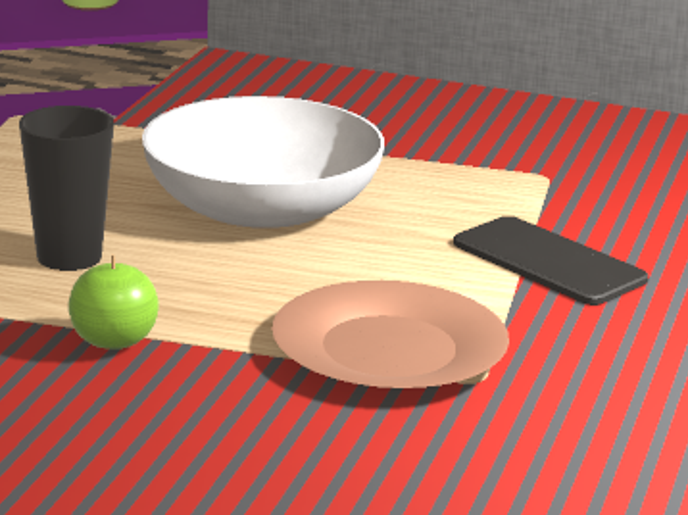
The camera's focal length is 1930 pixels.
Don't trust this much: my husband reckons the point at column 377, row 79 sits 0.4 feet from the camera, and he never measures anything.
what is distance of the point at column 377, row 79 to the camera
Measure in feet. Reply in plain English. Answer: The z-distance from the camera to the point at column 377, row 79 is 6.2 feet.
